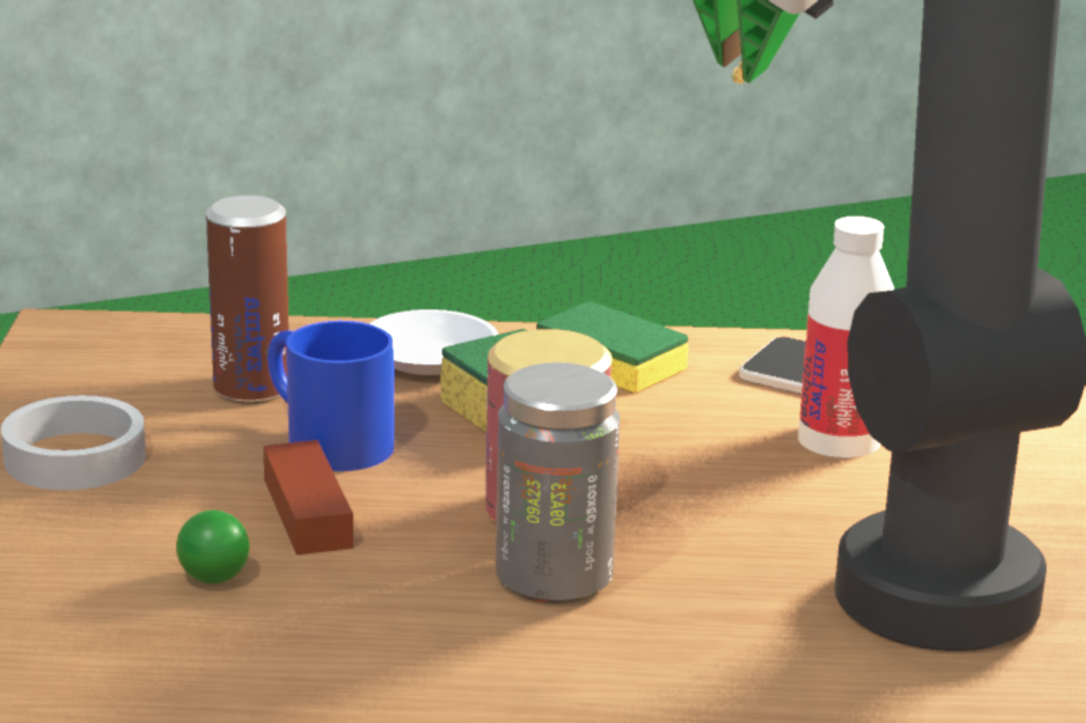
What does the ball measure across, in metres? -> 0.04 m
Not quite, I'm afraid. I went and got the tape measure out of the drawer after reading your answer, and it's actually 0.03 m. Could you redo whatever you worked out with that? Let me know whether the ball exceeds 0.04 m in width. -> no
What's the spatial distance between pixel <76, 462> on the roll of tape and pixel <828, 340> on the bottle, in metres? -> 0.35 m
